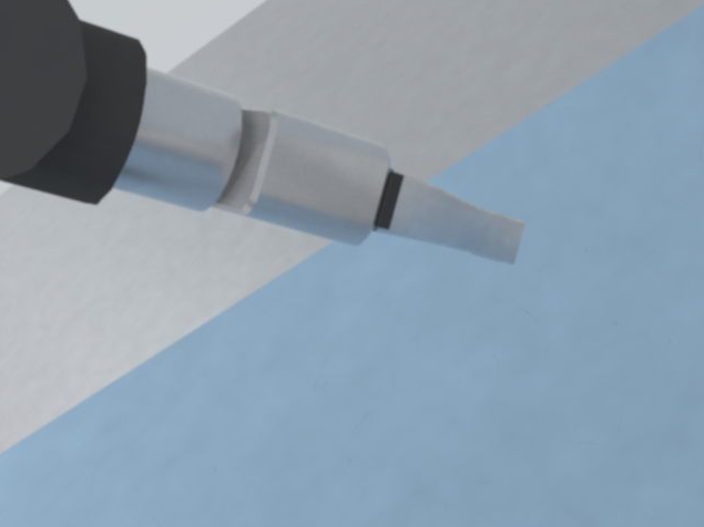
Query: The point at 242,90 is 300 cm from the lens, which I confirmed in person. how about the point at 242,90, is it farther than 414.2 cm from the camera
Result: no
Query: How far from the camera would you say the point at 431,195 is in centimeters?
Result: 38.1 cm
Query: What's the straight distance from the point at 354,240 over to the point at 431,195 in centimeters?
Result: 3.2 cm
